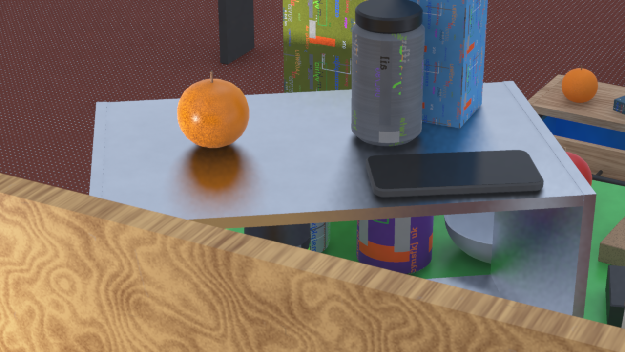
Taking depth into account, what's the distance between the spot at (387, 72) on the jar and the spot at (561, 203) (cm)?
19.5 cm
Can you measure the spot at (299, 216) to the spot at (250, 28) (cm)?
365.5 cm
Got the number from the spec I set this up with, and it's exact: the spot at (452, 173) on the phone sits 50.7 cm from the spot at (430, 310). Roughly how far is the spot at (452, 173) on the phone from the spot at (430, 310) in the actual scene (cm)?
50.7 cm
